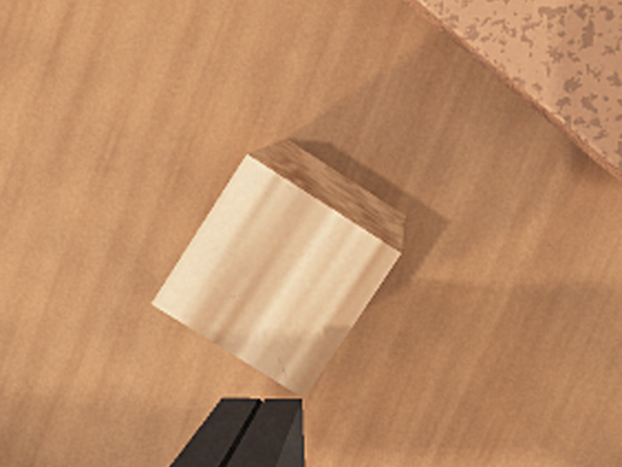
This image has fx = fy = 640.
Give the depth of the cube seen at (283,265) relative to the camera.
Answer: 13.6 centimetres
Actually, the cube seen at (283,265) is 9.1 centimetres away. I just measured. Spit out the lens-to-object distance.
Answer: 9.1 centimetres
